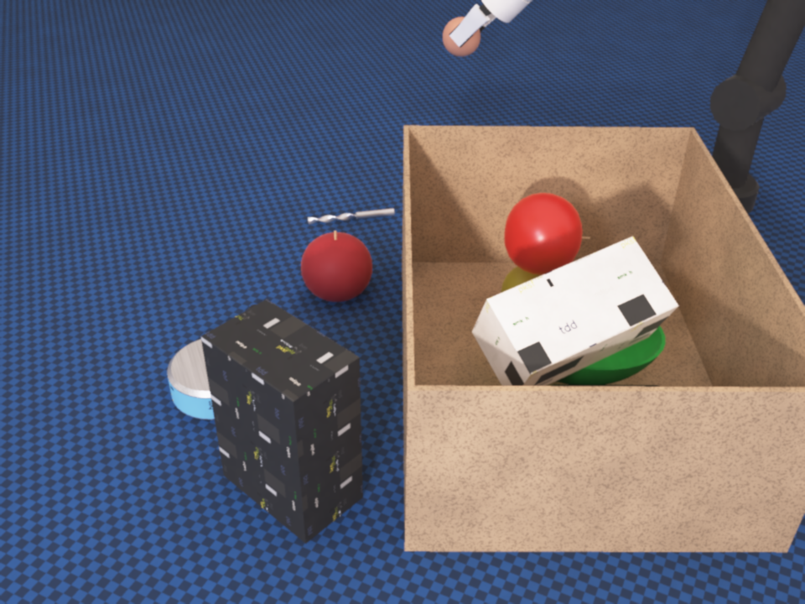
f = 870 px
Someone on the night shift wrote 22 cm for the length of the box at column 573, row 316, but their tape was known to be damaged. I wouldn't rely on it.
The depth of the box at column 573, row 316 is 64.4 cm.
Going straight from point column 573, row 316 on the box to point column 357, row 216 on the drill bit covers 47.4 cm.
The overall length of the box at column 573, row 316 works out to 14.6 cm.
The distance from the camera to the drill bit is 106.6 cm.
